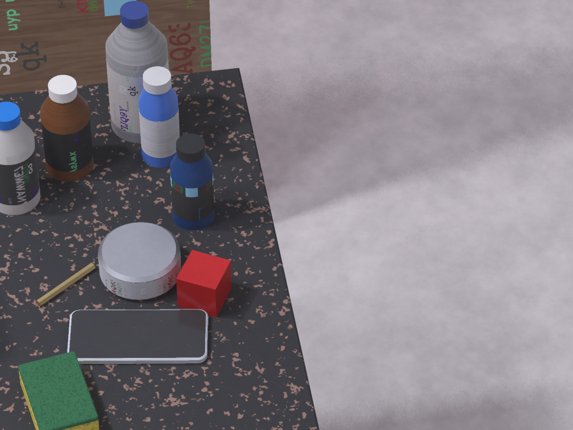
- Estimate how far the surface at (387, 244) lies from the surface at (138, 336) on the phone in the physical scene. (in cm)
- approximately 104 centimetres
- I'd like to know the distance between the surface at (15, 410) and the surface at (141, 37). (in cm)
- approximately 43 centimetres
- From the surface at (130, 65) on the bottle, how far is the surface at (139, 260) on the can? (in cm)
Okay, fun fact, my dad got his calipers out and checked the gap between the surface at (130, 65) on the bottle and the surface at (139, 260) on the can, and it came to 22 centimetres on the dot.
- 22 centimetres
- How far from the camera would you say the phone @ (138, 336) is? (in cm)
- approximately 242 centimetres
